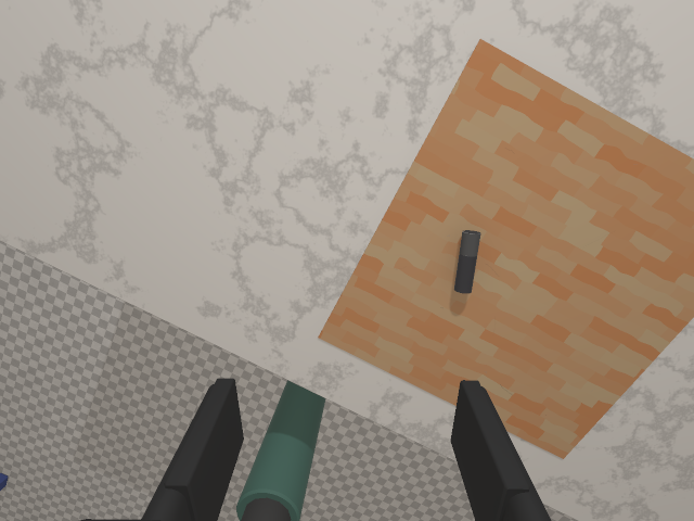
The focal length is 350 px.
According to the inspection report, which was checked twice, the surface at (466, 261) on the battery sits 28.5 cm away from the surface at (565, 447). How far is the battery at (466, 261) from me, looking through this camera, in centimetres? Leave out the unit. 35.9
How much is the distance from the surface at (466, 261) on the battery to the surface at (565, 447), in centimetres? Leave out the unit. 28.5
